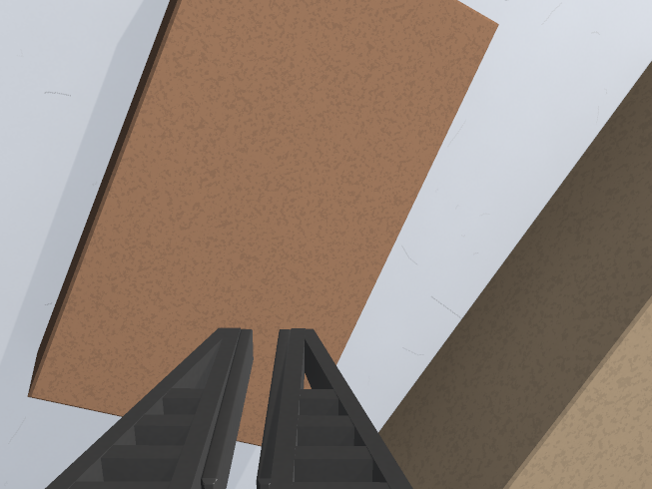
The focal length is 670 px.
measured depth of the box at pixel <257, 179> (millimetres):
172
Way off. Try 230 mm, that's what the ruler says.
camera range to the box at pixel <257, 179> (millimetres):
230
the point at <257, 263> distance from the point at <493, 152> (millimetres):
120
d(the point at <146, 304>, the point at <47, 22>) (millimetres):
101
